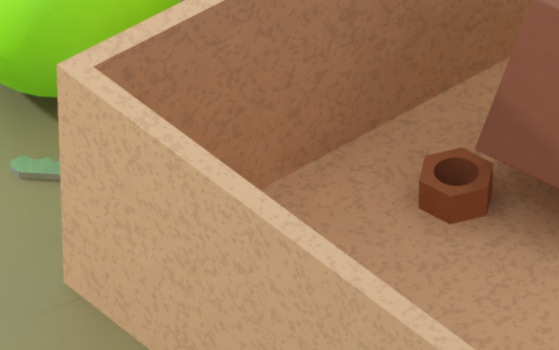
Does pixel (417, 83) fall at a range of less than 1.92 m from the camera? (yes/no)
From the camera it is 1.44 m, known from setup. yes
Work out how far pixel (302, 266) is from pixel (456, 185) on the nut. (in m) 0.14 m
